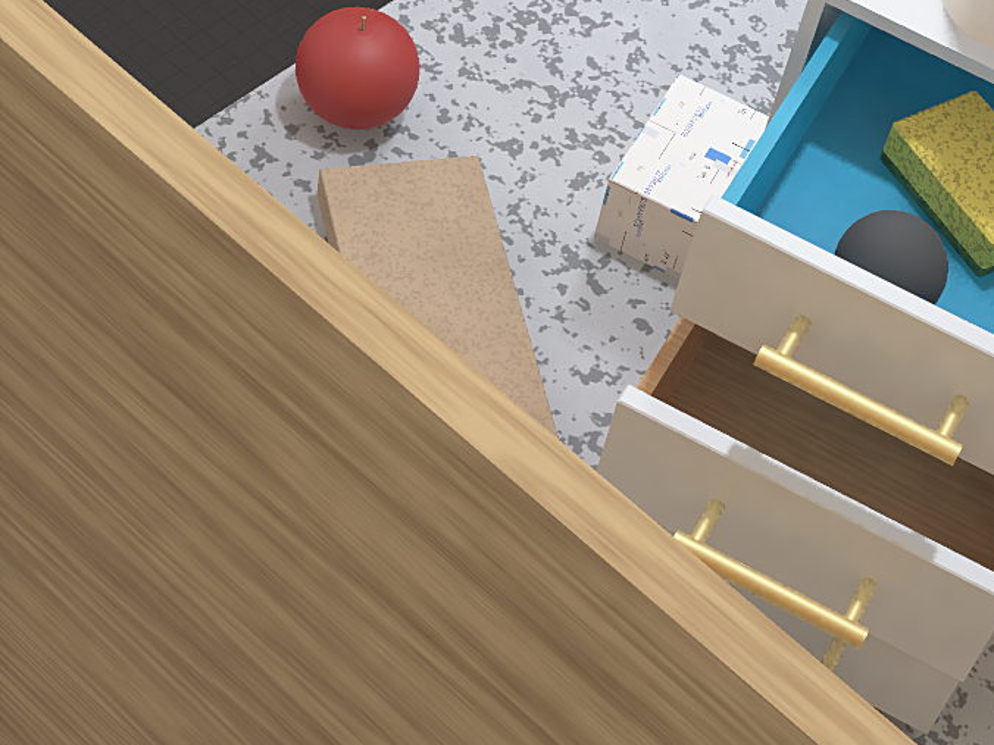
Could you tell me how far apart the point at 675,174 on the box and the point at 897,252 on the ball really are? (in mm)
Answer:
287 mm
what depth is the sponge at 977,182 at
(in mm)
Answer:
1201 mm
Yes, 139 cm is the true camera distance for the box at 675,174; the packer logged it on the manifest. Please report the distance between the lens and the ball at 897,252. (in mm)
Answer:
1130 mm
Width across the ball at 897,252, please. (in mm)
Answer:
50 mm
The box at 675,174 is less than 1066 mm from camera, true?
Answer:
no
